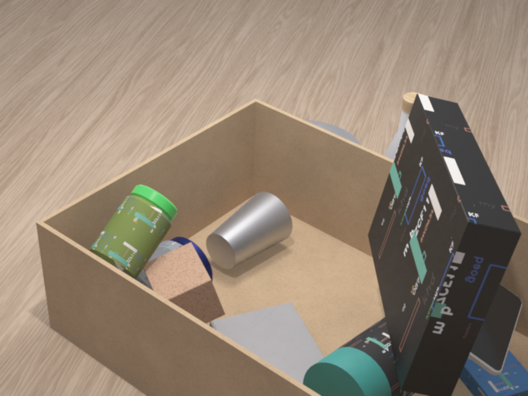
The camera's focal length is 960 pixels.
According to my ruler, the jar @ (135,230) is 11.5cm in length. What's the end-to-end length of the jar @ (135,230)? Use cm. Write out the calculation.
Actual size ≈ 11.5 cm (from the question)
Answer: 11.5 cm
